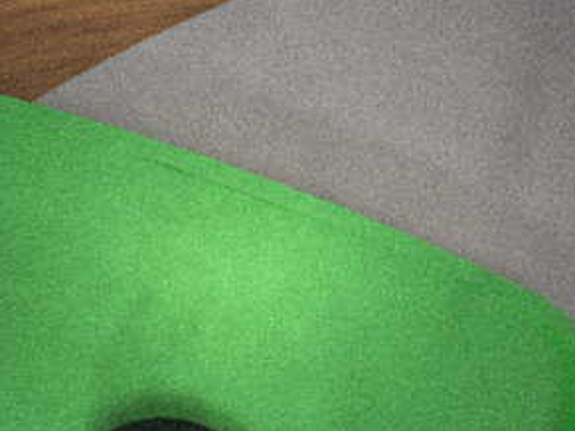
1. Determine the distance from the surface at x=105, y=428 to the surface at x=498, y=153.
From the surface at x=105, y=428 to the surface at x=498, y=153 it is 14.1 cm.
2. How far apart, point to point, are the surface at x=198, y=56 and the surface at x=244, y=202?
The distance from the surface at x=198, y=56 to the surface at x=244, y=202 is 4.2 cm.
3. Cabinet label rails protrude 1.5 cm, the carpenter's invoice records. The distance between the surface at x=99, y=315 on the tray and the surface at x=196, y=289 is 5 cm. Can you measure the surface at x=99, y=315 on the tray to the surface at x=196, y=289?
From the surface at x=99, y=315 on the tray to the surface at x=196, y=289 it is 5 cm.
